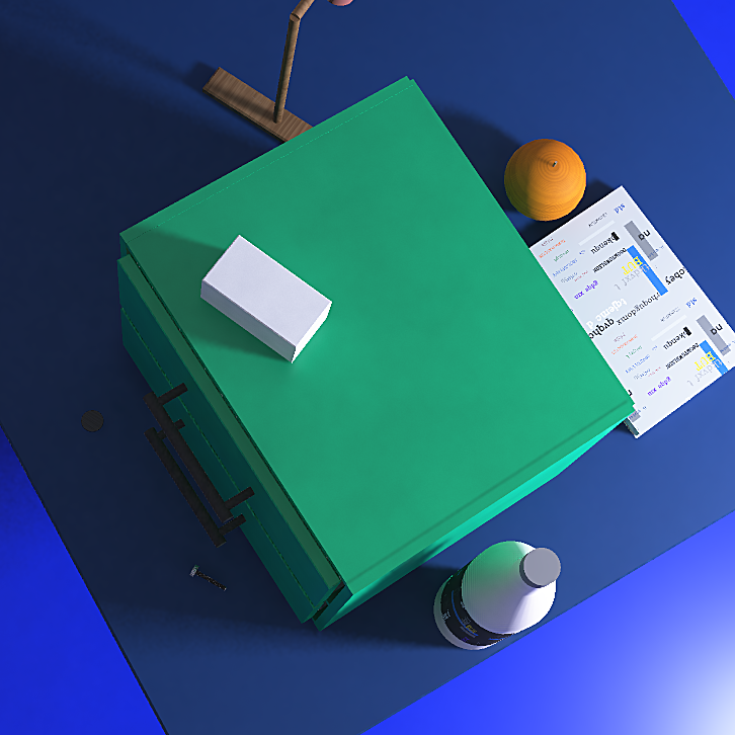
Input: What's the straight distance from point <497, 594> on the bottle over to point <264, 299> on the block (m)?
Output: 0.32 m.
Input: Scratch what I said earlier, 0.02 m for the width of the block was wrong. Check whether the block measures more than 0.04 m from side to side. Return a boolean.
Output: True
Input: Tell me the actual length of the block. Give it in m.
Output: 0.09 m.
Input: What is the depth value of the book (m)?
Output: 1.68 m.
